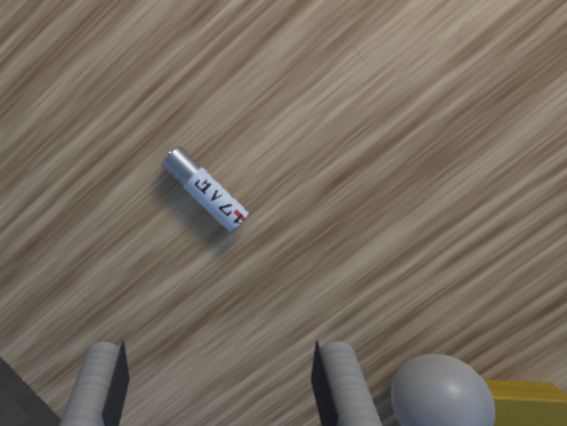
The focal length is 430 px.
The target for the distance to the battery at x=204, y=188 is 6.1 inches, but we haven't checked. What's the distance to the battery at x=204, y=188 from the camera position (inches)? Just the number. 8.3
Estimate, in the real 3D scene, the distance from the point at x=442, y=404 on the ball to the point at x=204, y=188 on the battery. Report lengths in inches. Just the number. 5.9
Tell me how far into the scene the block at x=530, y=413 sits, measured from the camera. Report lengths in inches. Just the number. 9.5
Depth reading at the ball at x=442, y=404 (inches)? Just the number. 8.2
